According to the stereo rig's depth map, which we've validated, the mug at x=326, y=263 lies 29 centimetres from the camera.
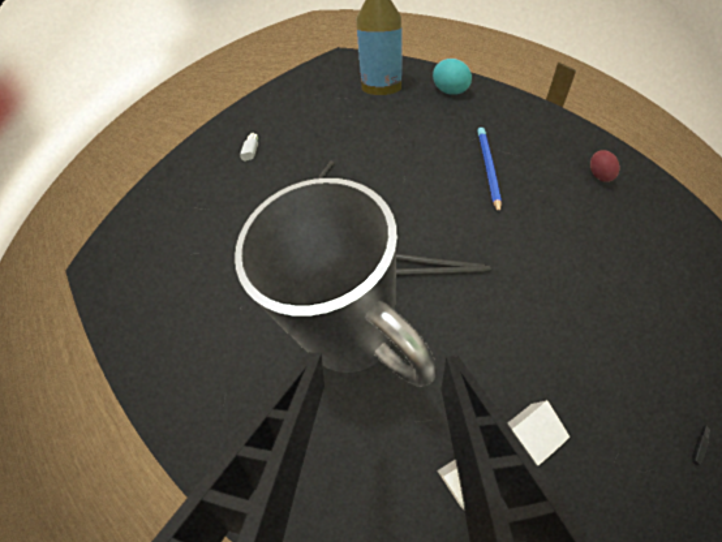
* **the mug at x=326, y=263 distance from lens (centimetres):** 29
